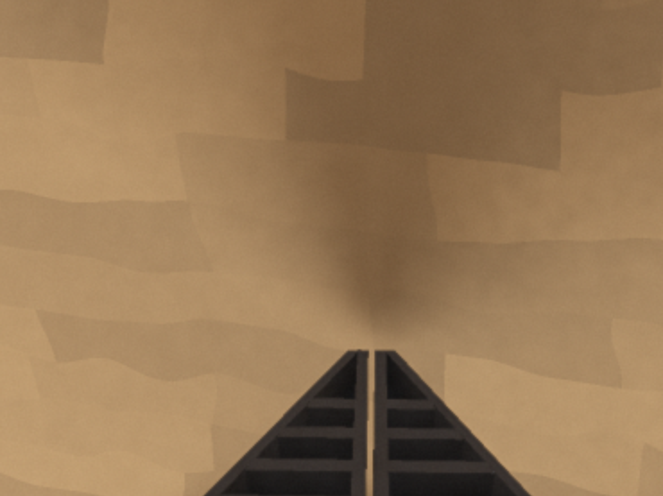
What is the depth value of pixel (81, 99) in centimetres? Approximately 11.6 centimeters.
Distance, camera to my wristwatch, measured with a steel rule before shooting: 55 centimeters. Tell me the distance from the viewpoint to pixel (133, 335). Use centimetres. Approximately 13.5 centimeters.
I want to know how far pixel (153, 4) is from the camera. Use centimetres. Approximately 10.5 centimeters.
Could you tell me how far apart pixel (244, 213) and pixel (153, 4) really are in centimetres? Approximately 3.4 centimeters.
